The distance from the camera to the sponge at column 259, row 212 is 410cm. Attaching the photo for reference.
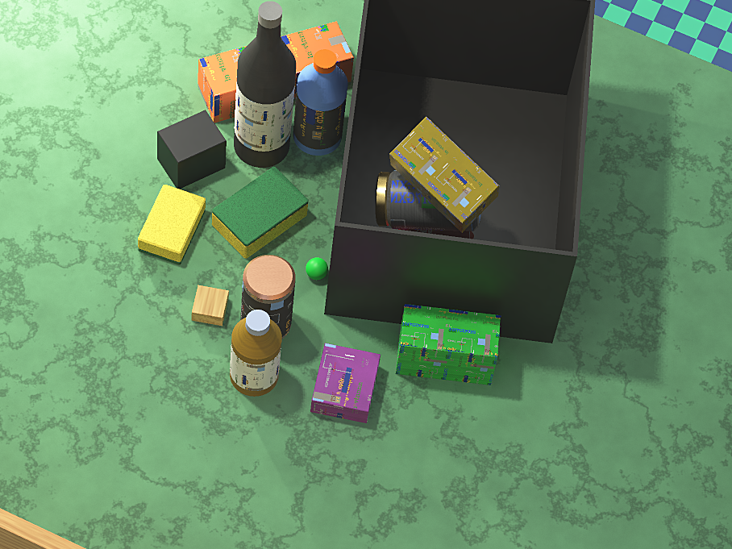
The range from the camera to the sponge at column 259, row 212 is 410cm.
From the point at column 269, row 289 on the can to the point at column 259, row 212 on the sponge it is 24cm.
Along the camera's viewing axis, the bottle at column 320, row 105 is 409cm out.
